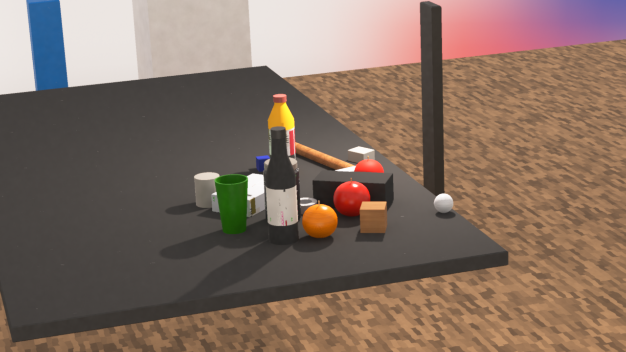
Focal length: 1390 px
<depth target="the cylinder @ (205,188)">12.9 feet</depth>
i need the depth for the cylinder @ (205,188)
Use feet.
The camera is 12.9 feet from the cylinder @ (205,188).
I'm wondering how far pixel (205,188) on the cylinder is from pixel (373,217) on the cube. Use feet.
I get 1.8 feet.
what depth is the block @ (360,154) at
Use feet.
14 feet from the camera.
